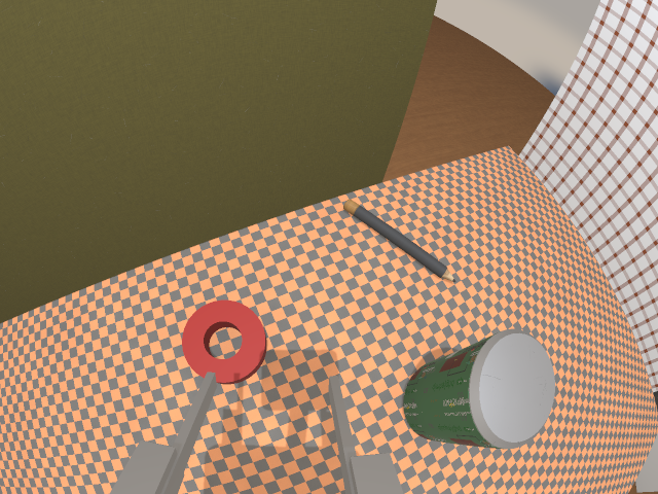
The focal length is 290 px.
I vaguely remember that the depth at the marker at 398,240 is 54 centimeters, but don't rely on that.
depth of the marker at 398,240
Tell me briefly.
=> Around 29.5 centimeters.
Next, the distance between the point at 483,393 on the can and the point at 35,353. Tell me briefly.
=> 39.5 centimeters
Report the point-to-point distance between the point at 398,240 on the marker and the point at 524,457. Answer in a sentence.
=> They're about 27.3 centimeters apart.
